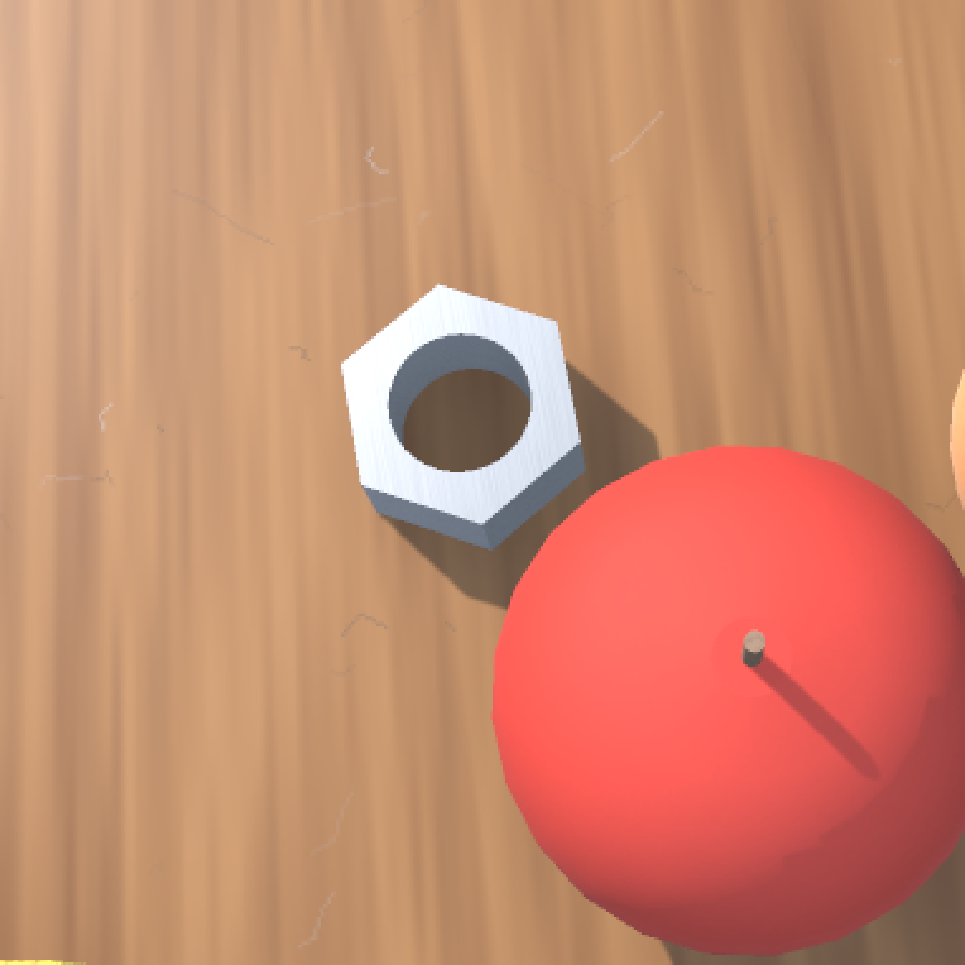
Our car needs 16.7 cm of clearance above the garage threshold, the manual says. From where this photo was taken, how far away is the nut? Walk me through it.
Physical span ≈ 3.2 cm
Edge pixels: (355, 436), (572, 400)
Span in the image = √((572 − 355)² + (436 − 400)²) = 220 px
Focal length ≈ 2100 px
Depth = focal length × physical span / span in the image = 2100 × 3.2 / 220 = 30.5 cm
